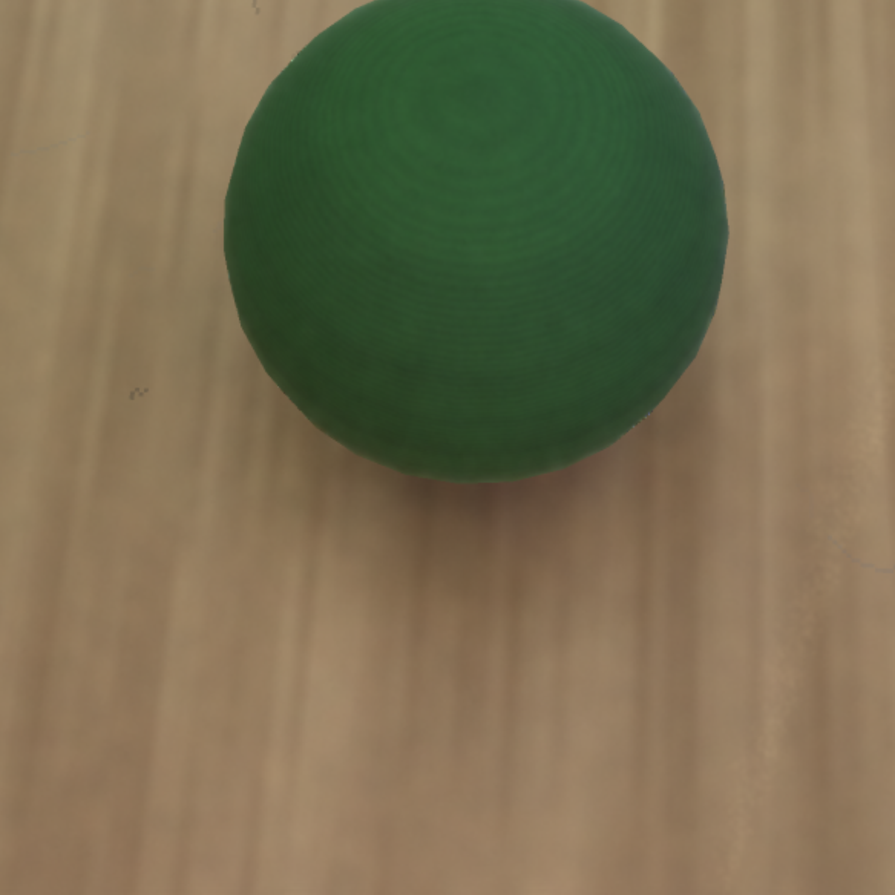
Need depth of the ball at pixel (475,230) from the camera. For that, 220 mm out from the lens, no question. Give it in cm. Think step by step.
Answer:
Distance: about 22.0 cm (from the question)
No estimate is needed, so the answer is 22.0 cm.
